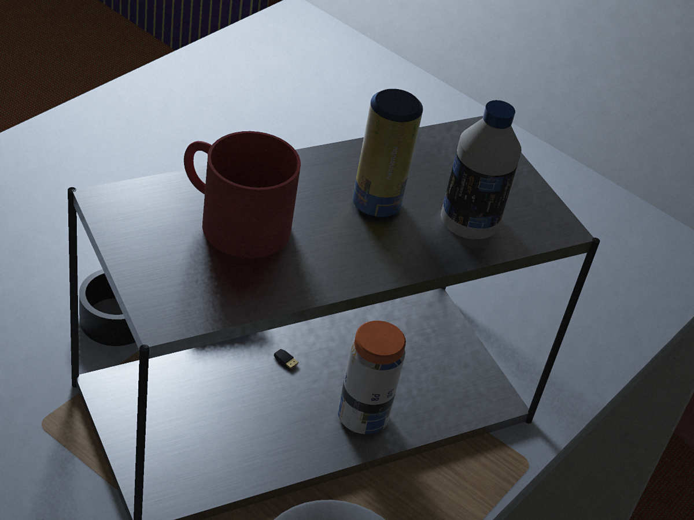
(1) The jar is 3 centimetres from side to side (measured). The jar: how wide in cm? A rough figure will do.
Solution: 3
